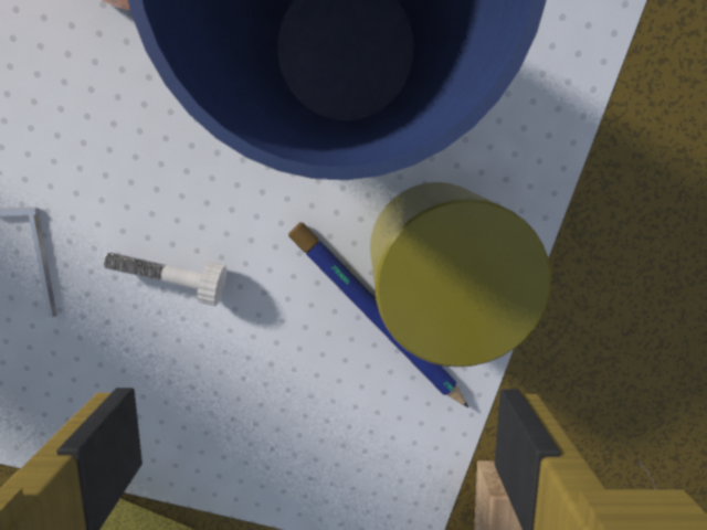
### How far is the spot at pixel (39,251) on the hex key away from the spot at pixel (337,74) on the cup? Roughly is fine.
16 centimetres

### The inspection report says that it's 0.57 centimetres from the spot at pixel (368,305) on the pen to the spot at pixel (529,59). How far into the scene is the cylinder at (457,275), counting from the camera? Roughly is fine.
17 centimetres

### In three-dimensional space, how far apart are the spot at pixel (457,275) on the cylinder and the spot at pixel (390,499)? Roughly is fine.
16 centimetres

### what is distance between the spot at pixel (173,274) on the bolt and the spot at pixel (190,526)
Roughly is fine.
15 centimetres

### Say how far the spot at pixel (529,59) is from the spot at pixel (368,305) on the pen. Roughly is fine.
I think there's been a mix-up: it looks like 13 centimetres, not 0.57 centimetres.

